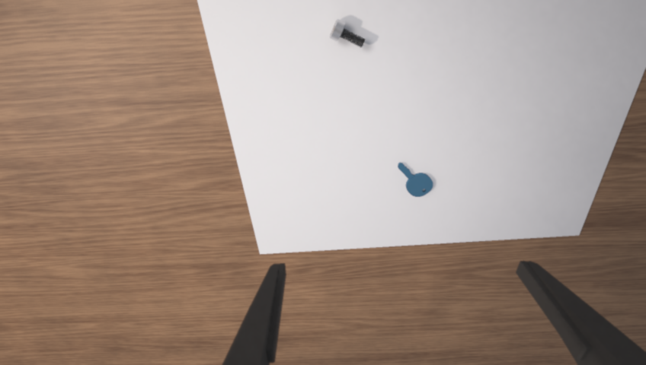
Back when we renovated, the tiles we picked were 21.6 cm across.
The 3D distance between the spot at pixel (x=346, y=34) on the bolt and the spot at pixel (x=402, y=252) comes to 25.2 cm.
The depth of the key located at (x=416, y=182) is 33 cm.
